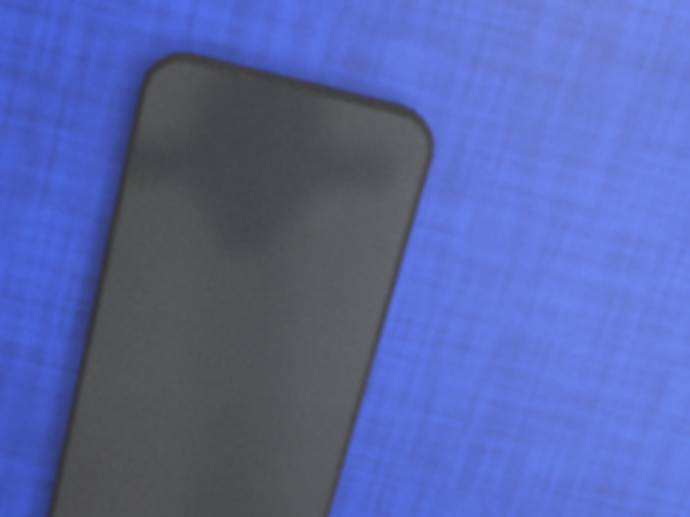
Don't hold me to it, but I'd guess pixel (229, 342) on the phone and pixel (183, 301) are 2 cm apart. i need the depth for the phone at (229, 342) 23.4 cm
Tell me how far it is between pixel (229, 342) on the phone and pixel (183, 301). 1.5 cm
